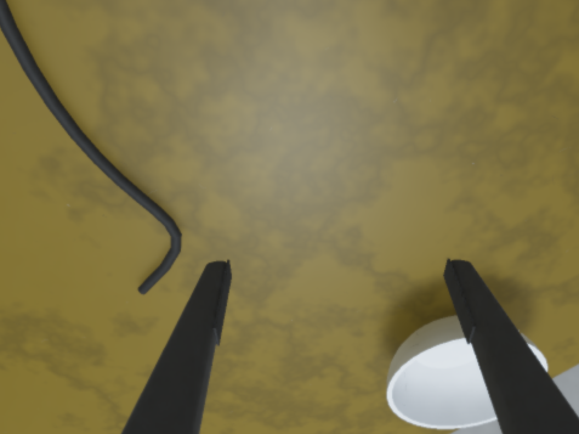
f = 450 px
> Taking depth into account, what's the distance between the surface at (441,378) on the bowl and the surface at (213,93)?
around 259 millimeters
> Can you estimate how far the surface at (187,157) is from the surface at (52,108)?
around 61 millimeters
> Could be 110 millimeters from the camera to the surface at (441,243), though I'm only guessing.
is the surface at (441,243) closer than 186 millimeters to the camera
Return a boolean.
false
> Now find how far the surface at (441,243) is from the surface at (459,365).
around 119 millimeters
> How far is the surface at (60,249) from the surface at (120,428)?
around 194 millimeters
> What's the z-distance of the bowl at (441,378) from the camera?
around 328 millimeters
